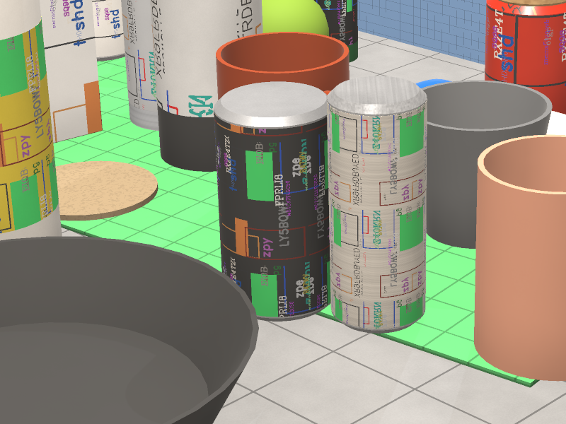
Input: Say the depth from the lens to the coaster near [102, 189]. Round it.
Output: ~106 cm
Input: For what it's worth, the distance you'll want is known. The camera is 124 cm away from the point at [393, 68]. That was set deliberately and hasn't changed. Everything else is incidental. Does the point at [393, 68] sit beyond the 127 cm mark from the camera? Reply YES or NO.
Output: NO
